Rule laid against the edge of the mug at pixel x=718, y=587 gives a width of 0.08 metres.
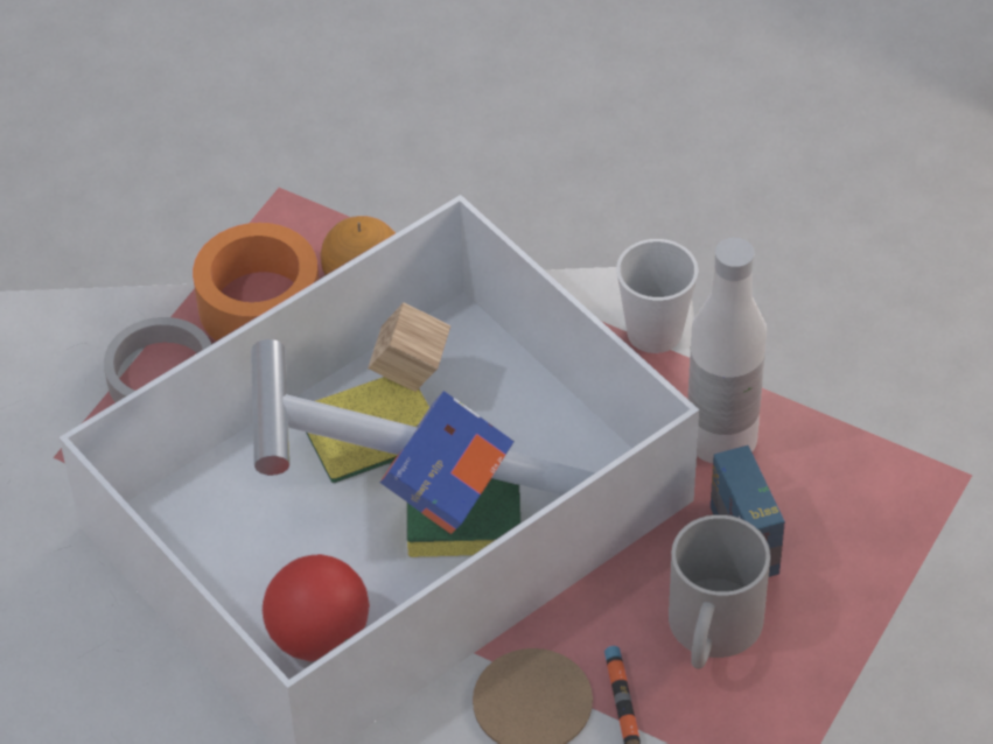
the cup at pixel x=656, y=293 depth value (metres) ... 2.54
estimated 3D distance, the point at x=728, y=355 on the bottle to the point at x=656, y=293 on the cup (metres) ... 0.23
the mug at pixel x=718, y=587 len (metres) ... 0.12
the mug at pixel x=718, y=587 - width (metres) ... 0.08
